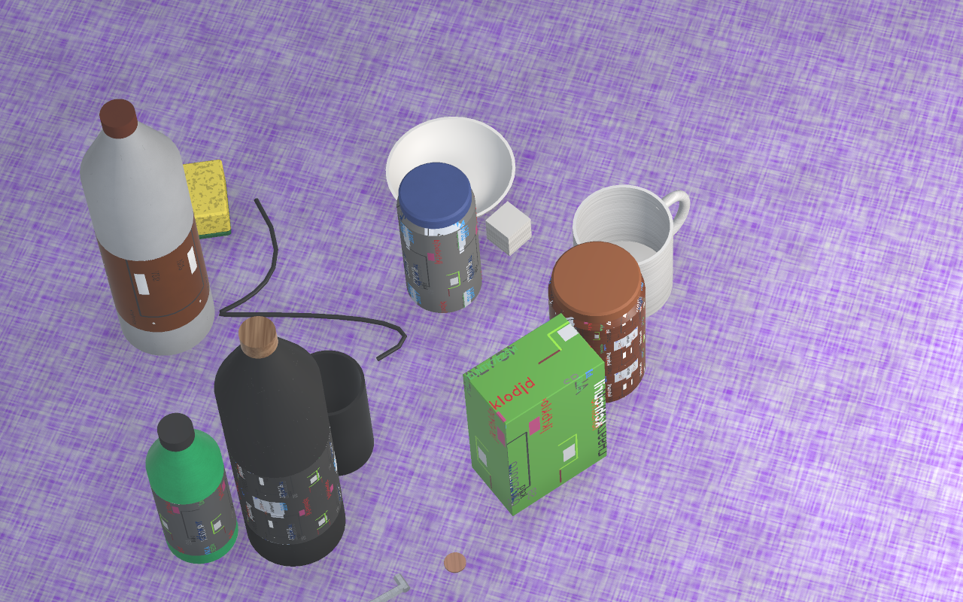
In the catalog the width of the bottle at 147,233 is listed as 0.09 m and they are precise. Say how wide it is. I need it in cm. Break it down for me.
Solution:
Physical size = 9.0 cm (your figure)
There's nothing to calculate: the width is 9.0 cm.
